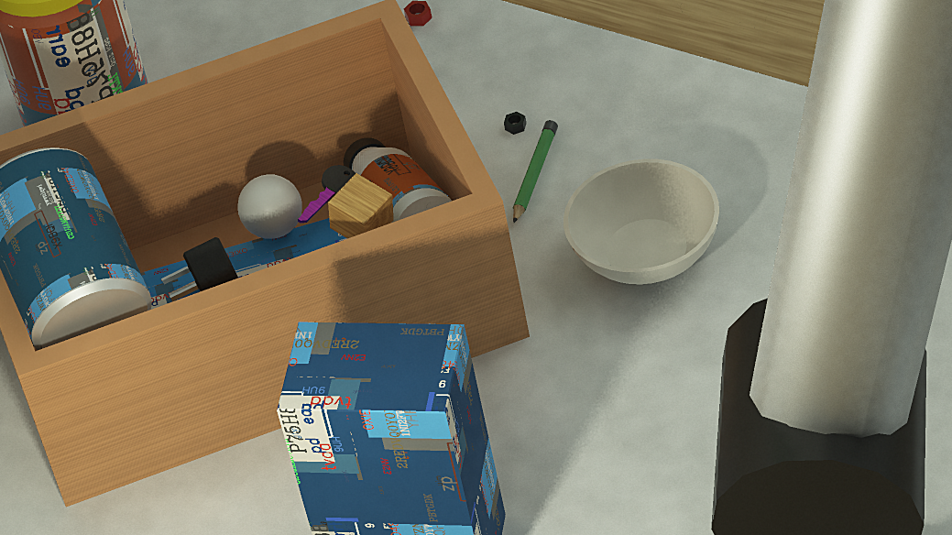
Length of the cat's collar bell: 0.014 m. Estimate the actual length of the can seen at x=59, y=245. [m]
0.12 m
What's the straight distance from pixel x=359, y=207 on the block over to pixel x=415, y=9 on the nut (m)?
0.31 m
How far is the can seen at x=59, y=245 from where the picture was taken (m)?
2.04 m
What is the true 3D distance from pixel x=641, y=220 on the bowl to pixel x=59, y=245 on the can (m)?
0.38 m
